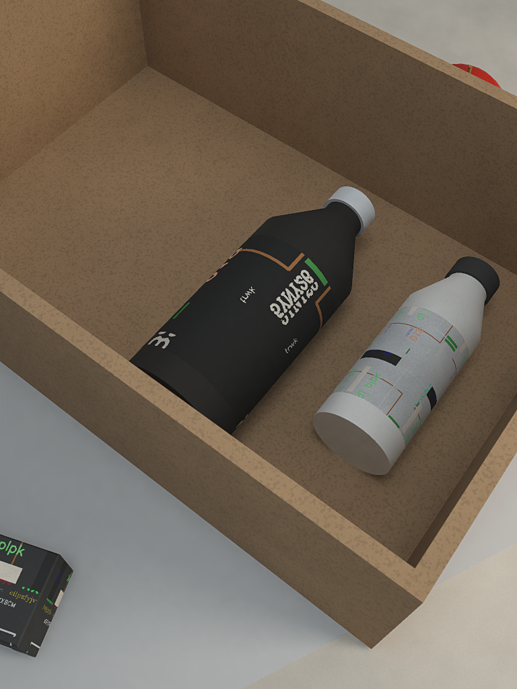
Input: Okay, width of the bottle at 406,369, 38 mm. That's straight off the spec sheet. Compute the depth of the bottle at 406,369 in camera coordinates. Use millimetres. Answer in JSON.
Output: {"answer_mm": 312}
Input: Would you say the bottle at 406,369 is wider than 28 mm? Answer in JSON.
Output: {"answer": true}
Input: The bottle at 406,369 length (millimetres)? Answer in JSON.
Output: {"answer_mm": 115}
